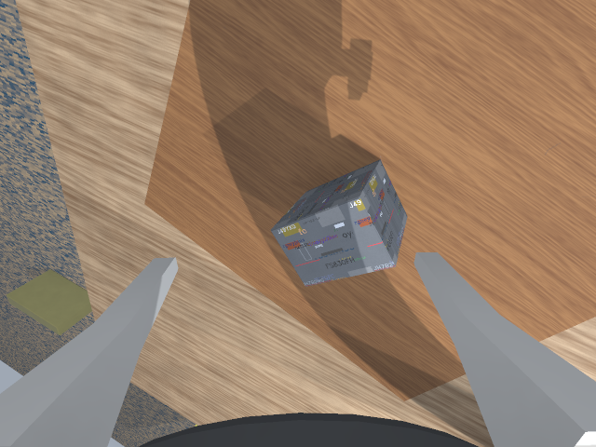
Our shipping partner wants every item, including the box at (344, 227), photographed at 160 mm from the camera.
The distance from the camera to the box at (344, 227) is 186 mm.
